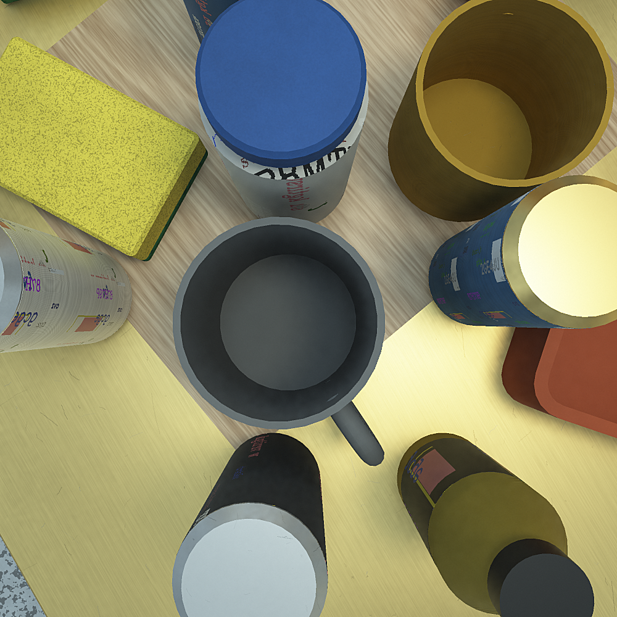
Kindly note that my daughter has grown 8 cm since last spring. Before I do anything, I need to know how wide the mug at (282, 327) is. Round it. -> 8 cm
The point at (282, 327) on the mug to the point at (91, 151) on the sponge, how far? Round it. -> 14 cm
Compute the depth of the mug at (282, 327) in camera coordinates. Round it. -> 33 cm
